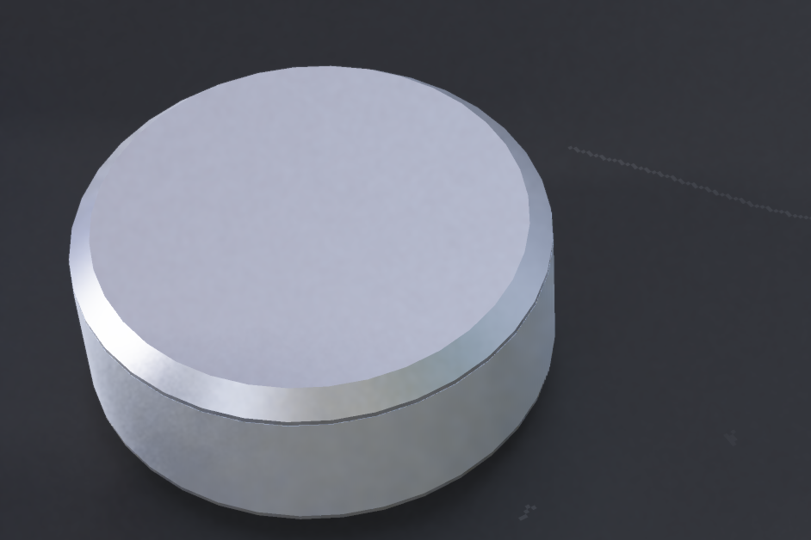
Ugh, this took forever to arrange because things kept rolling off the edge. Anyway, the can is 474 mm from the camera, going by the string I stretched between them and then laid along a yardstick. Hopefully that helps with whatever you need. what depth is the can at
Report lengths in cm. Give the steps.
Distance from the camera = 47.4 cm (from the question)
No estimate is needed, so the answer is 47.4 cm.
